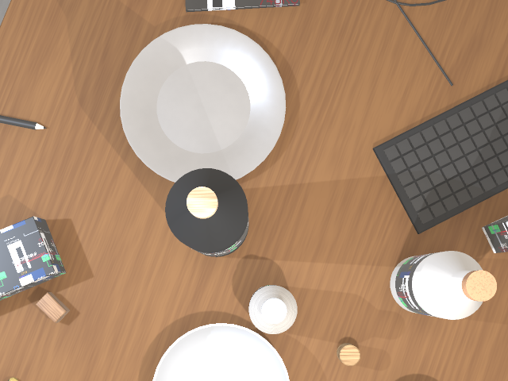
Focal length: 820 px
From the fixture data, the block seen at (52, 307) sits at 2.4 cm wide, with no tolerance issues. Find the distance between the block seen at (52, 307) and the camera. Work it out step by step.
Real size = 2.4 cm, as given
Endpoints: (46, 314), (59, 300)
Apparent size = sqrt((59 - 46)^2 + (314 - 300)^2) = 19 px
Distance from the camera = focal length * real size / apparent size = 820 * 2.4 / 19 = 103.6 cm
